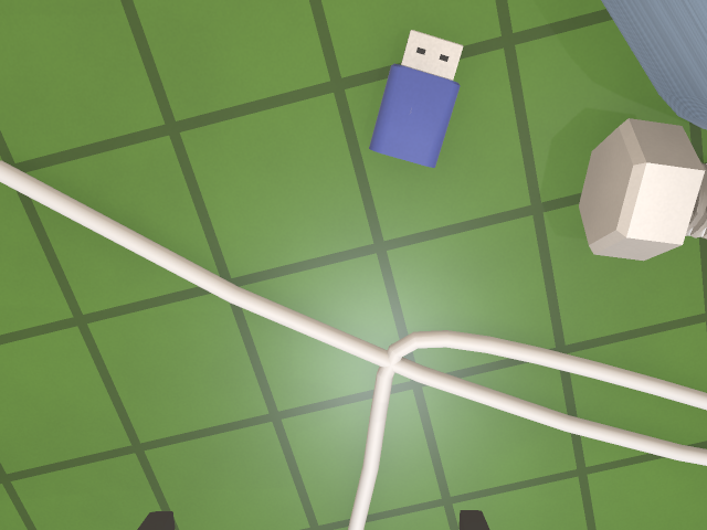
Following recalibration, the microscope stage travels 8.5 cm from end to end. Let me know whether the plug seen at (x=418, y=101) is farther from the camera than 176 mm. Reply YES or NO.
NO
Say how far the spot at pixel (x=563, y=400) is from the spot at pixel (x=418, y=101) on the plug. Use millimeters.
It's about 106 mm.
